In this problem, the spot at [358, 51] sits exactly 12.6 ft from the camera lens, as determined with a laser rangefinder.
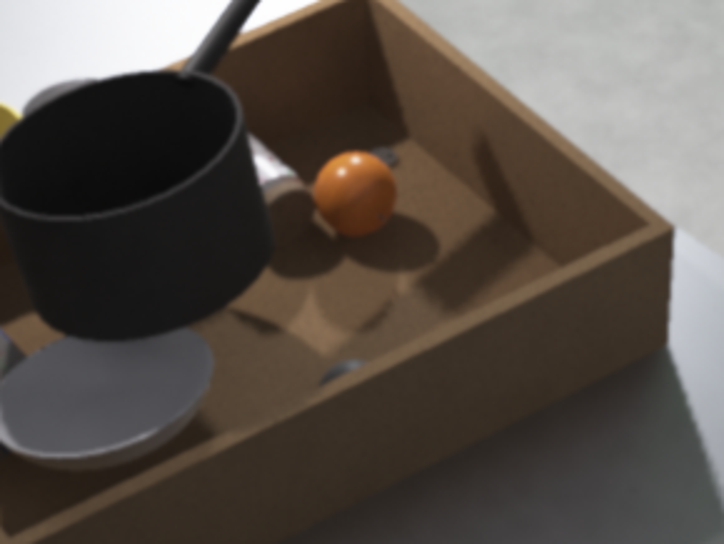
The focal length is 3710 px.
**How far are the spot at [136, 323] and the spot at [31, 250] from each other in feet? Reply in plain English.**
I get 0.4 ft.

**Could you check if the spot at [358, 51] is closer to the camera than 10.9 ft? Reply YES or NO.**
NO

